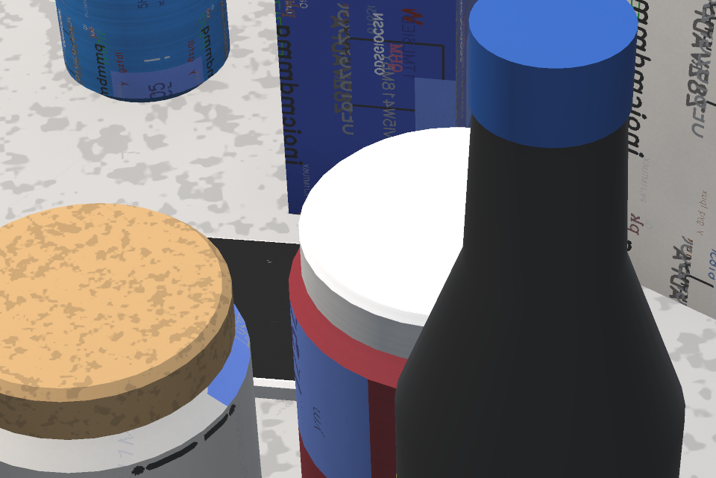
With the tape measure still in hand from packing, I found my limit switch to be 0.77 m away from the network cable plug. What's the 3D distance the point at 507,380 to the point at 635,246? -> Straight-line distance, the point at 507,380 to the point at 635,246: 0.269 m.
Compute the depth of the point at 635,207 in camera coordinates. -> Seen from the camera, the point at 635,207 lies at a depth of 0.634 m.
